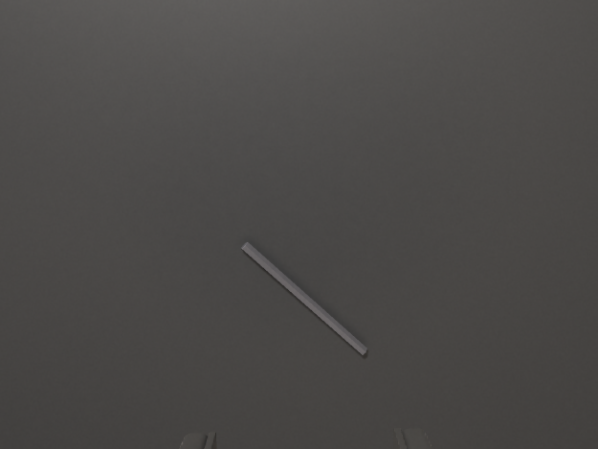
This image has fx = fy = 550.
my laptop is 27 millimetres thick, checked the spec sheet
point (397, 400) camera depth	212 millimetres
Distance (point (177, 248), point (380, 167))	74 millimetres
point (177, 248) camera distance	191 millimetres
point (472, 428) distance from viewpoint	217 millimetres
